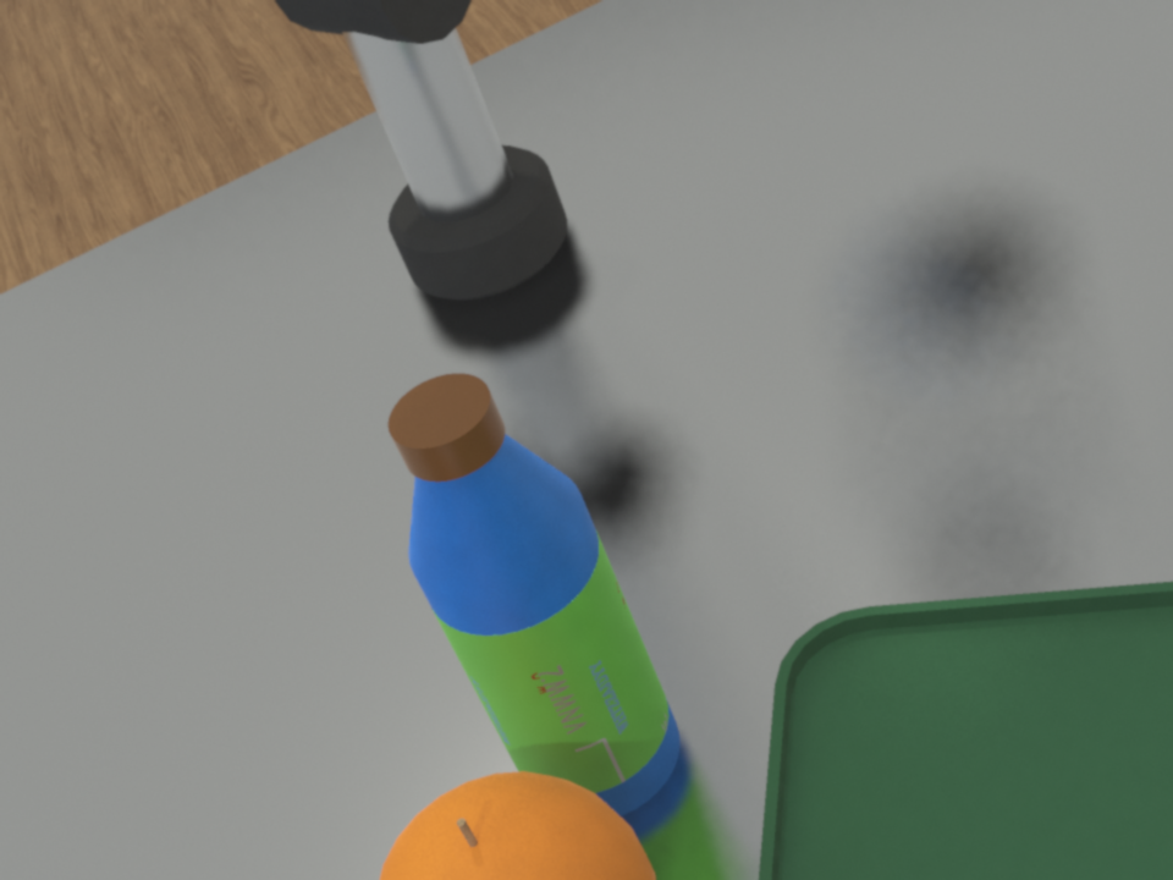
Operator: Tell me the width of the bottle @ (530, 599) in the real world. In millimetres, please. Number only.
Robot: 52
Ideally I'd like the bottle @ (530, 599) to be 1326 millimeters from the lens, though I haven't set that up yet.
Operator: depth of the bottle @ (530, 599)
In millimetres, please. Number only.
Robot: 498
